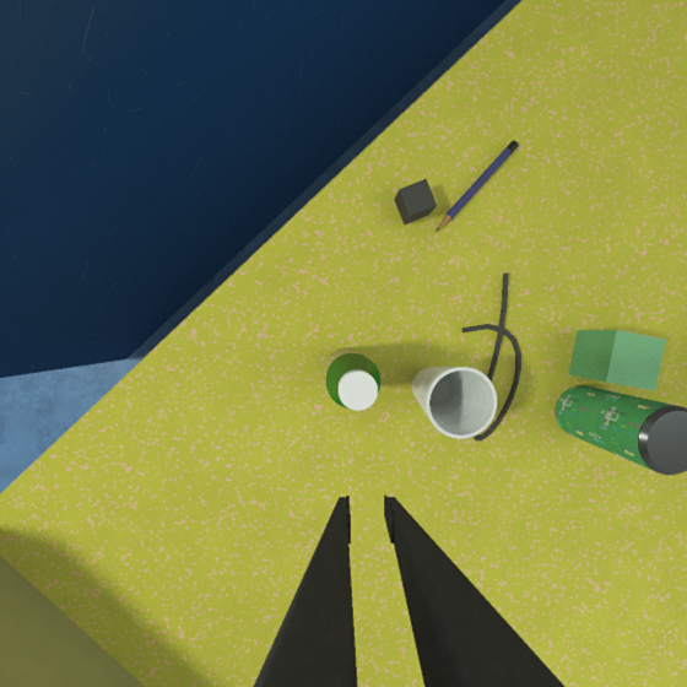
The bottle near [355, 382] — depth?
10.2 in

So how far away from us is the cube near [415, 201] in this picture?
14.8 in

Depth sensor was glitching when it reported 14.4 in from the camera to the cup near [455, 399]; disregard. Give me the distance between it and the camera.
15.6 in

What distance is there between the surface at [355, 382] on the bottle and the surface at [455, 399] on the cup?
7.4 in

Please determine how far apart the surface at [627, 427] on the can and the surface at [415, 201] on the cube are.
12.3 in

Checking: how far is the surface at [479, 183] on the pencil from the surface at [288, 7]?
13.7 in

